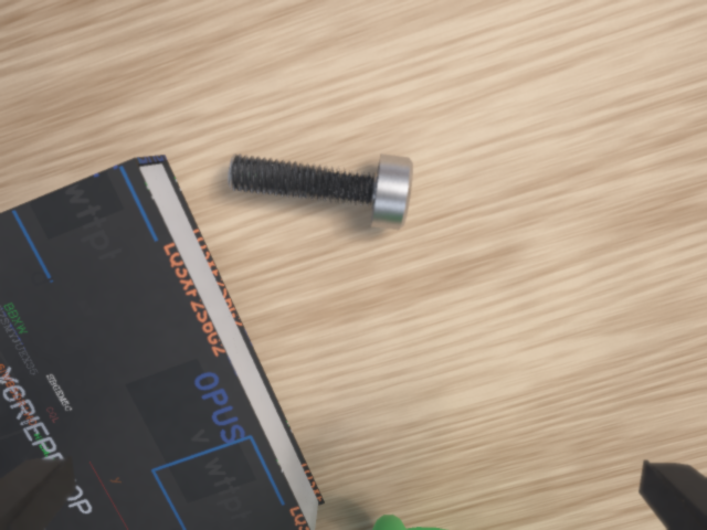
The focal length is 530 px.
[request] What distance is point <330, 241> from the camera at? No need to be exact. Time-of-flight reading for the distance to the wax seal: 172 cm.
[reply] Roughly 18 cm.
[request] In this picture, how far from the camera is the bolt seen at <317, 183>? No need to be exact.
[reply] Roughly 16 cm.
